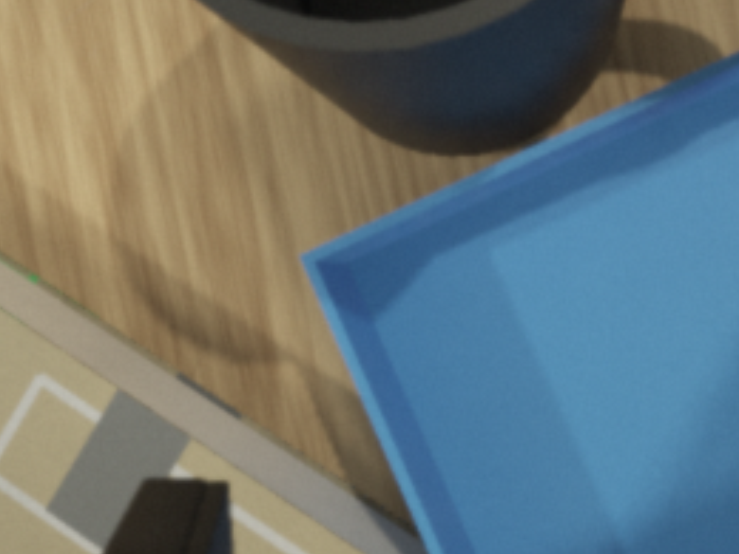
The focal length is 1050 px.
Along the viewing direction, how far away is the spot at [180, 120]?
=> 221 mm.
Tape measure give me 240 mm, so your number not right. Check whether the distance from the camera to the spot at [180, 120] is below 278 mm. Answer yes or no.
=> Yes.
